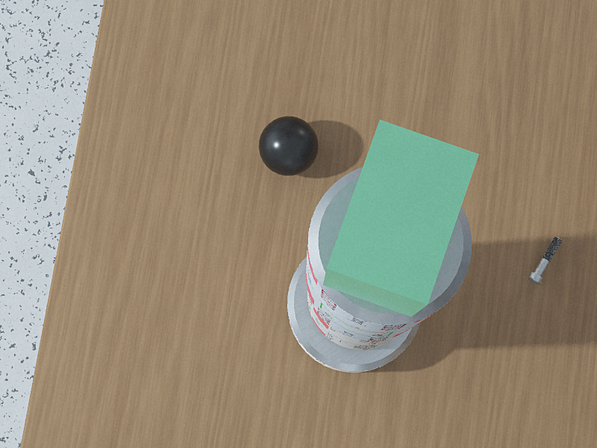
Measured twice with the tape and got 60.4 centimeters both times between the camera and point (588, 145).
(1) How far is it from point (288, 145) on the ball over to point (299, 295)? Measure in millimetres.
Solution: 80
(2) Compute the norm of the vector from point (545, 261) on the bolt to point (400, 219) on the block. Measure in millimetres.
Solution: 295
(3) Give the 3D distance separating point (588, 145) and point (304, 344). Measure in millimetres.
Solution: 199
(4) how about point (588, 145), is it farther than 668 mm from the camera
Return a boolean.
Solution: False
